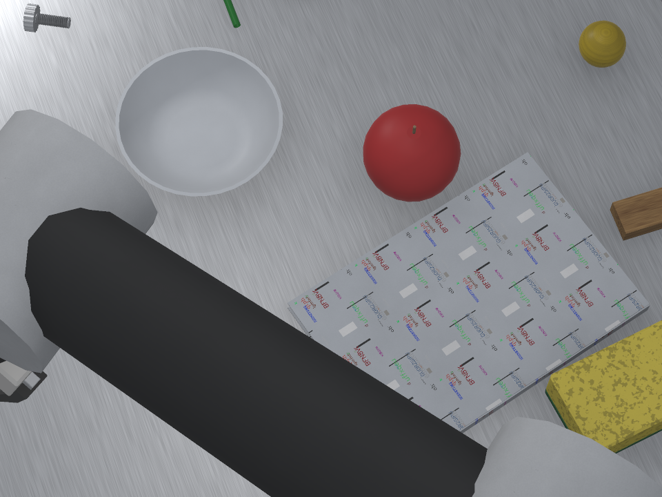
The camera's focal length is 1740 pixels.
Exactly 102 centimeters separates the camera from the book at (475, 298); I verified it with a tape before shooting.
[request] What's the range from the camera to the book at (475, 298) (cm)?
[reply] 102 cm.
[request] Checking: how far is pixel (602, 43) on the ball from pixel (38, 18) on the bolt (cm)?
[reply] Approx. 35 cm.
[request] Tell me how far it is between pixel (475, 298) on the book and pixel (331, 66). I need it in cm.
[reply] Approx. 18 cm.
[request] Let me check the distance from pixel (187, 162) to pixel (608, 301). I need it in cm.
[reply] Approx. 26.6 cm.
